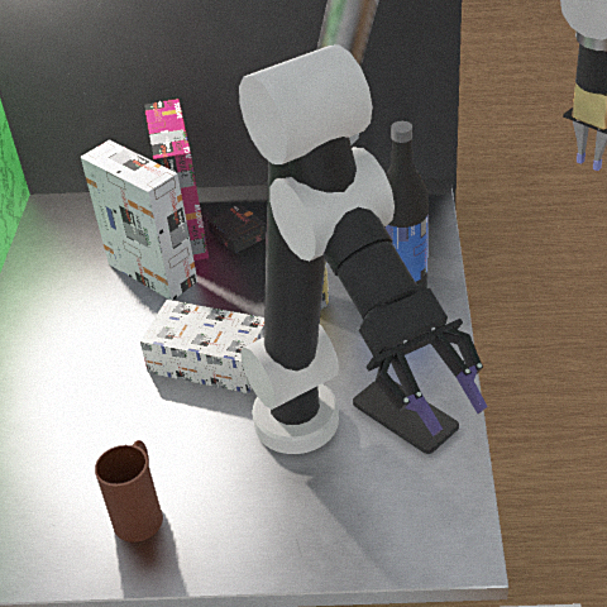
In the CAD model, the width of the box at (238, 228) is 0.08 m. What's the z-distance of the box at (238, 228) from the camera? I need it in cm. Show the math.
Real span ≈ 8.0 cm, as given
Endpoints: (218, 238), (258, 218)
Span in pixels = √((258 - 218)² + (238 - 218)²) = 45 px
Focal length ≈ 1030 px
Depth = focal length · real span / span in pixels = 1030 · 8.0 / 45 = 183.1 cm
